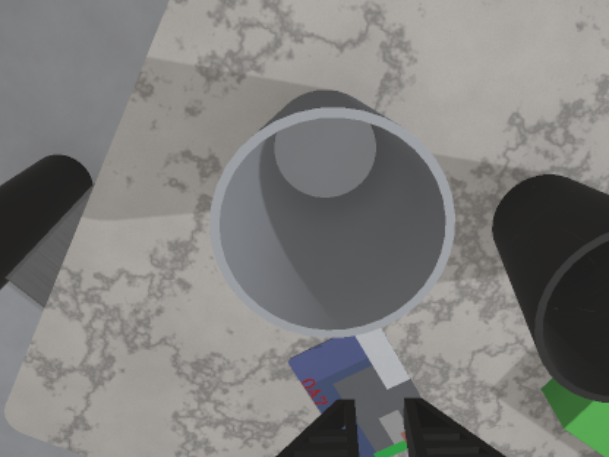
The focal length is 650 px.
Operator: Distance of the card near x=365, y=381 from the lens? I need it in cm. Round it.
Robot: 35
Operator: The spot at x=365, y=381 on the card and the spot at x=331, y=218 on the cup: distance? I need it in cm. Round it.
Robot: 11
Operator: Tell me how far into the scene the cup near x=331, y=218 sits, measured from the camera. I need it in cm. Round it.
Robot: 29
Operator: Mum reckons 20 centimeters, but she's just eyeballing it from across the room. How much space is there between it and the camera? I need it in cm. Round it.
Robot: 29
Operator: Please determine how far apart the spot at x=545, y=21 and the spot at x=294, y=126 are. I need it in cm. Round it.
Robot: 12
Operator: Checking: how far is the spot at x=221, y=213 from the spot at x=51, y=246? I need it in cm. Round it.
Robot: 16
